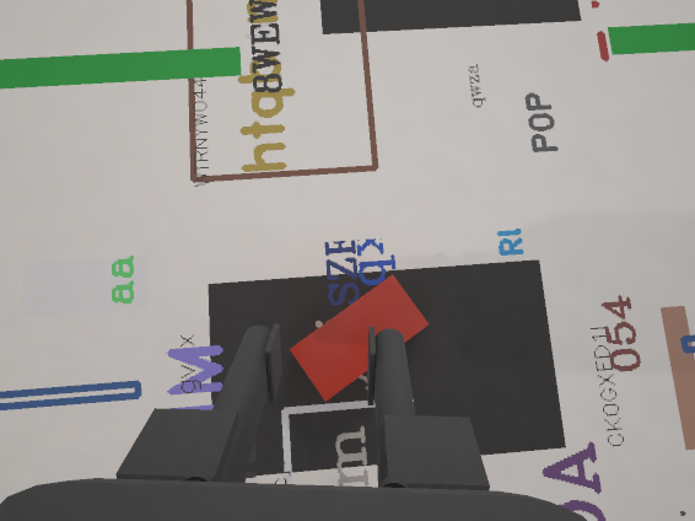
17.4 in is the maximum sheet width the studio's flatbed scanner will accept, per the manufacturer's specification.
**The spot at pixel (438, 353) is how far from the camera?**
7.3 in

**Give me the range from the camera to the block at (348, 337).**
6.5 in

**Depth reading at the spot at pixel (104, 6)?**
7.9 in

